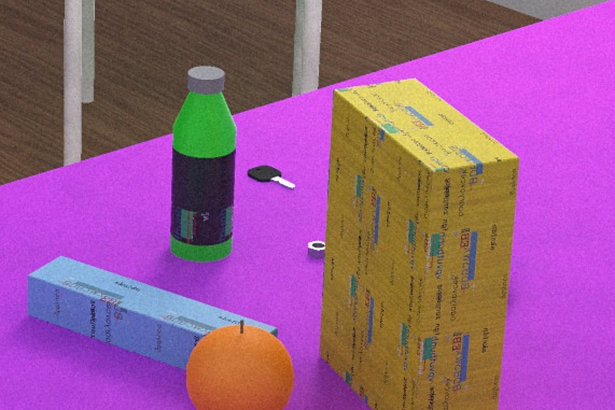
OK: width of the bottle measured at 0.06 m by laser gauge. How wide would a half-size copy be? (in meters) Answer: Going by the figure you gave, it's 0.03 m.
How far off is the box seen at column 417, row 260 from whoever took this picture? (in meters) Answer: The camera is 2.07 m from the box seen at column 417, row 260.
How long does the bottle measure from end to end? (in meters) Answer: It's 0.2 m long.
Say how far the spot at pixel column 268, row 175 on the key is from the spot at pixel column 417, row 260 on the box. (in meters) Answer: Straight line: 0.58 m.
